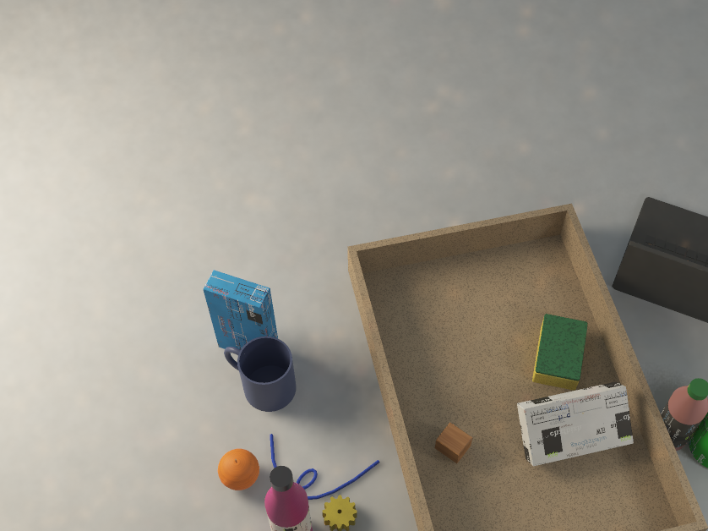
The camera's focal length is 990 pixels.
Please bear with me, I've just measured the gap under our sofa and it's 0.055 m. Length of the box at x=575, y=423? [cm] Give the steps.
Distance from the camera: about 152.2 cm
Endpoints: (522, 435), (628, 412)
Apparent size = sqrt((628 - 522)^2 + (435 - 412)^2) = 108 px
Real size = distance from the camera * apparent size / focal length = 152.2 * 108 / 990 = 16.6 cm
